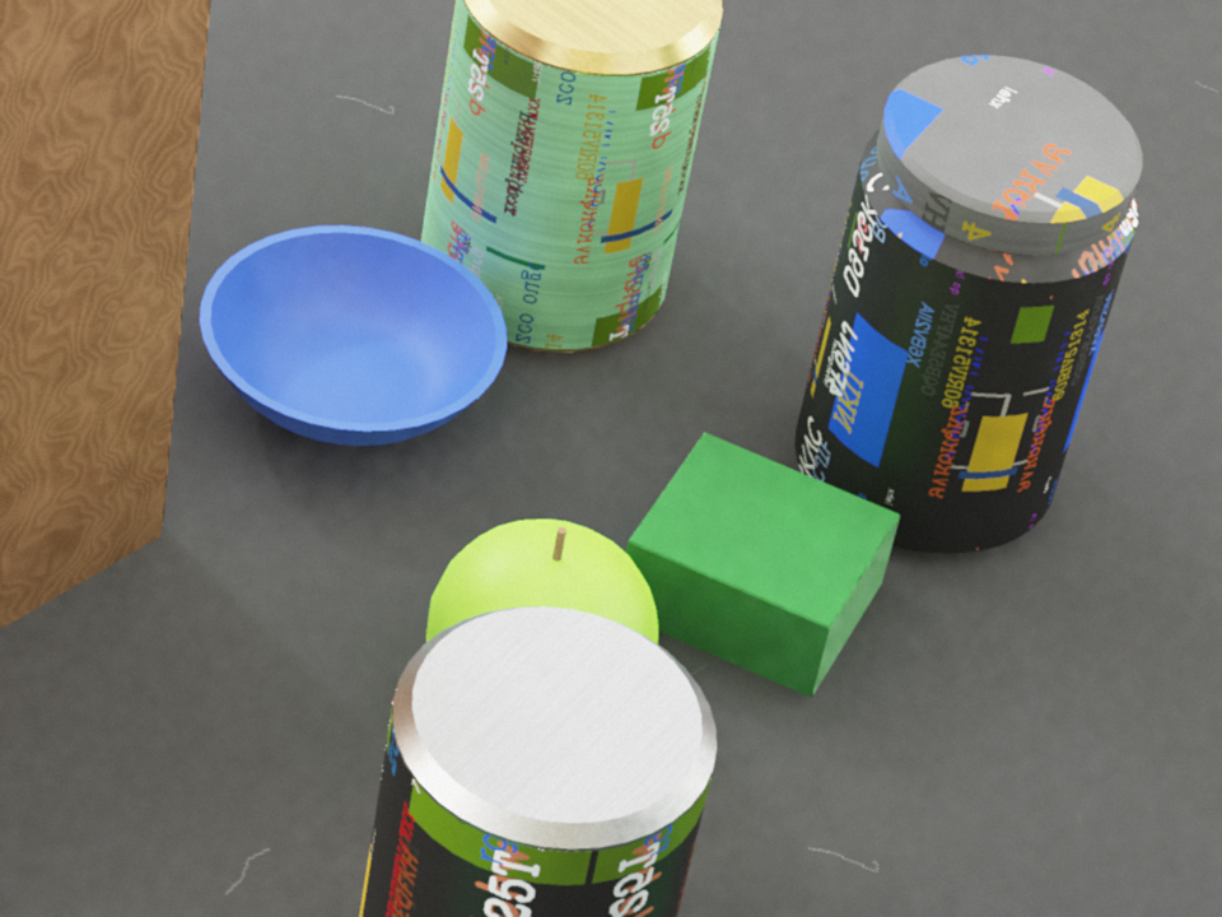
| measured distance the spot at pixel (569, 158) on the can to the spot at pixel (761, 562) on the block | 12.8 cm |
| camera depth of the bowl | 111.4 cm |
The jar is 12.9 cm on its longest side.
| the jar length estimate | 12.9 cm |
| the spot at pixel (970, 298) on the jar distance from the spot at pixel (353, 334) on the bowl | 19.5 cm |
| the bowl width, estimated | 8.5 cm |
